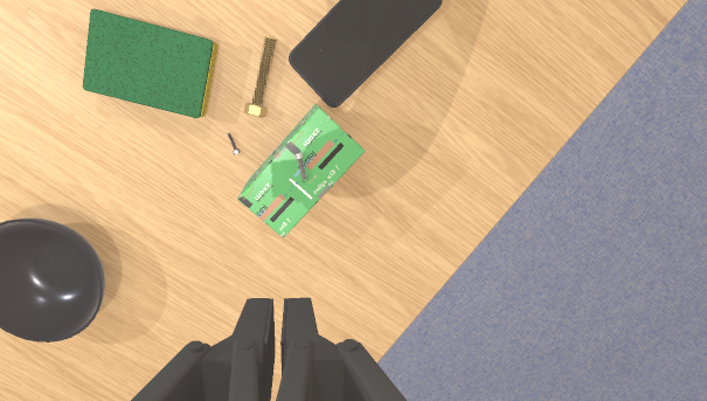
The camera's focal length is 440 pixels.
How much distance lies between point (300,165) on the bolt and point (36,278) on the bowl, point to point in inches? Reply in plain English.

Roughly 13.1 inches.

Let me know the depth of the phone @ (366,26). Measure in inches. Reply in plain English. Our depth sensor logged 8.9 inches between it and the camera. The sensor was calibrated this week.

Based on your figure, 8.9 inches.

